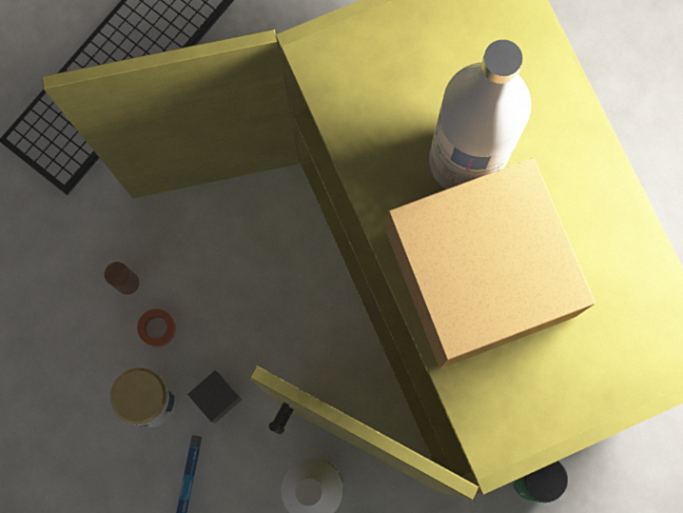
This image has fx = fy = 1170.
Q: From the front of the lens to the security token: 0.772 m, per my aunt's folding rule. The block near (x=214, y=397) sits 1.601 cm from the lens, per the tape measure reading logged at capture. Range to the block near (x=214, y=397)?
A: It looks closer to 1.601 m, so I'd double-check that 1.601 cm.
